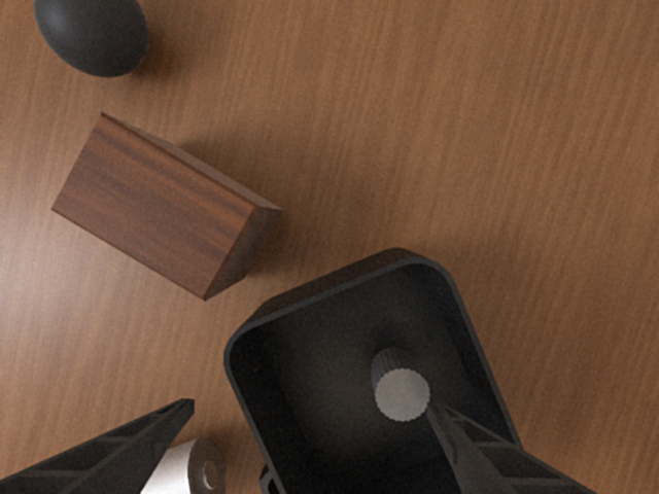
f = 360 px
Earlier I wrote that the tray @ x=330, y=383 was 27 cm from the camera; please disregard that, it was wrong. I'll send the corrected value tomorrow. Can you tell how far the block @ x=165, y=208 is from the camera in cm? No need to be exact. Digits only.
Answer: 12
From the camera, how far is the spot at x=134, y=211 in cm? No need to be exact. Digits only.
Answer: 12
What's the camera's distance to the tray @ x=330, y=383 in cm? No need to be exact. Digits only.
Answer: 17
